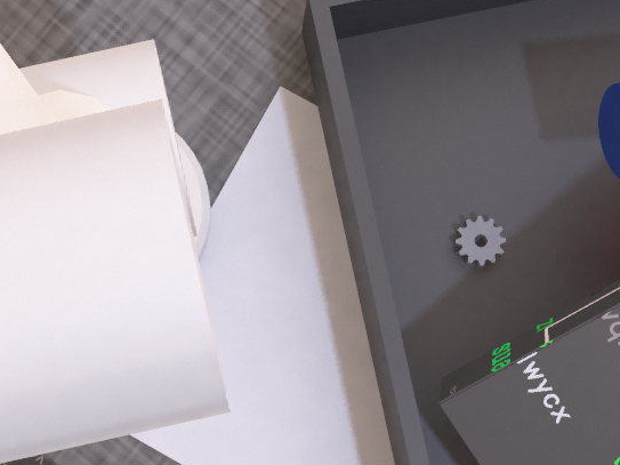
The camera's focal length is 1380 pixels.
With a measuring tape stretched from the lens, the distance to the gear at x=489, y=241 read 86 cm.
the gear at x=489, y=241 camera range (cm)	86
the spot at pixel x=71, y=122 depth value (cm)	40
